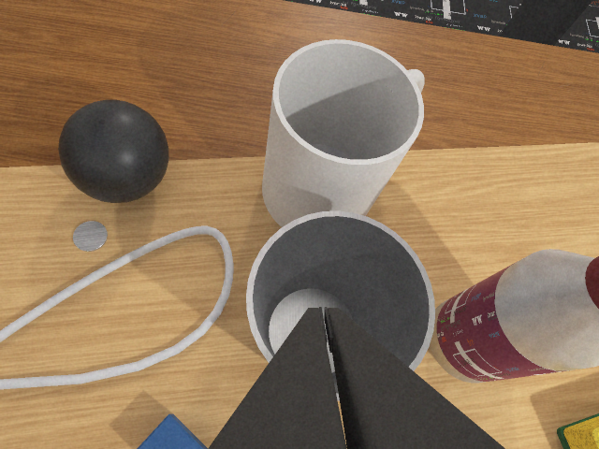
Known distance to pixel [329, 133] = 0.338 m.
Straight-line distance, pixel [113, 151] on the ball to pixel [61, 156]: 0.037 m.
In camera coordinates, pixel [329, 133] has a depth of 0.338 m.
